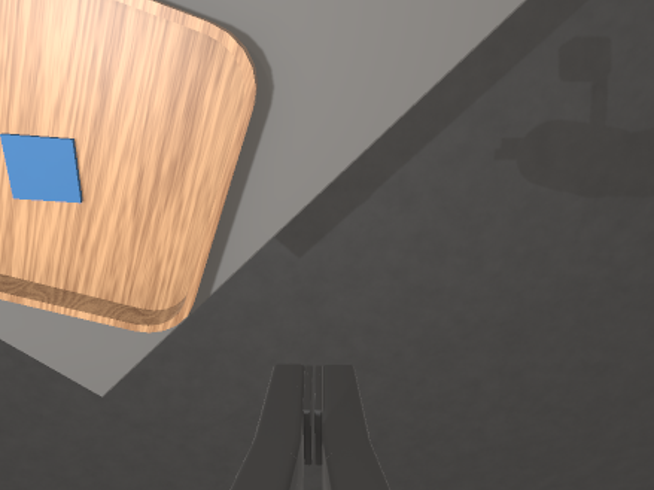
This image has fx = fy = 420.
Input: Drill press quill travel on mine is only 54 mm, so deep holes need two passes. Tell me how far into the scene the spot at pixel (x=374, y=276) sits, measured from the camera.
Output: Its depth is about 1245 mm.
